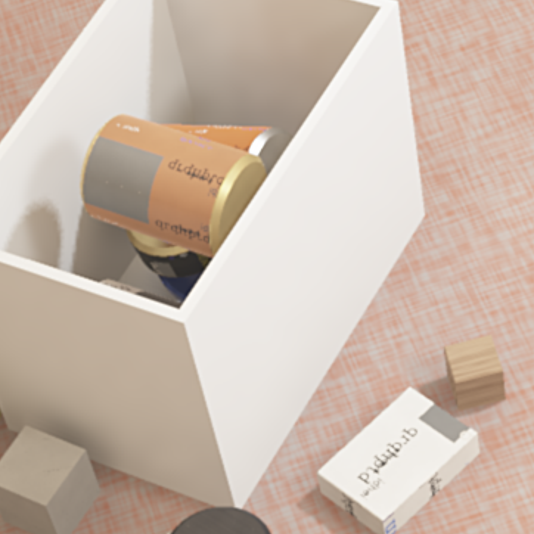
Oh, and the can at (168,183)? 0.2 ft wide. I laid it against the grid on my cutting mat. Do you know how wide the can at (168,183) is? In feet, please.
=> 0.2
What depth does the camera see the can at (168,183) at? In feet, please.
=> 4.1
